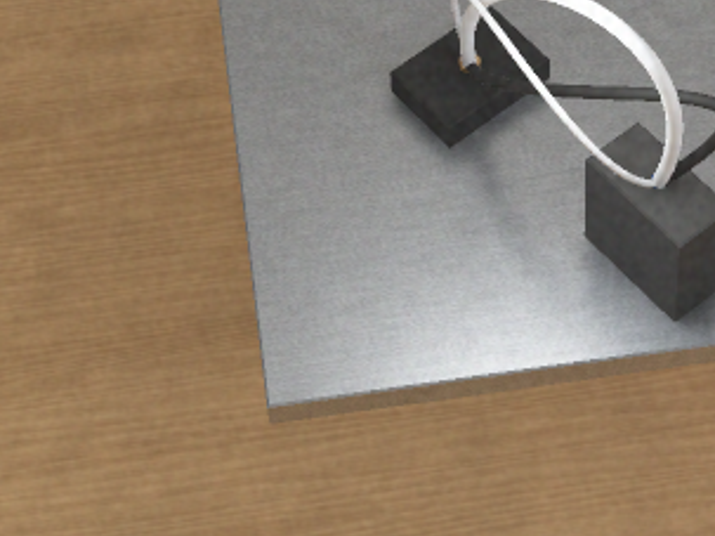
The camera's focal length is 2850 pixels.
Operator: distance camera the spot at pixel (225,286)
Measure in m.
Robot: ~3.12m
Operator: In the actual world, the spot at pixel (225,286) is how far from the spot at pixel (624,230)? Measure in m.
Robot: ~0.94m
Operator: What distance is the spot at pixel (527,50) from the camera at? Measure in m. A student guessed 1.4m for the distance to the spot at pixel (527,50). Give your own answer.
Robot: ~2.39m
